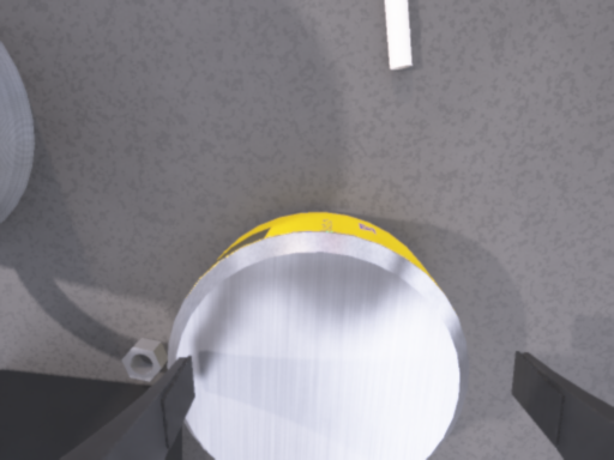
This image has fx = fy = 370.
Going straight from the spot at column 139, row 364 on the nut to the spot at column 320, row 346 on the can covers 0.08 meters.
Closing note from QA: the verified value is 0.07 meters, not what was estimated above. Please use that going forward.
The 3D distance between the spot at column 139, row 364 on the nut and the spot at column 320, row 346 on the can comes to 0.07 meters.
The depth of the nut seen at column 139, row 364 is 0.12 meters.
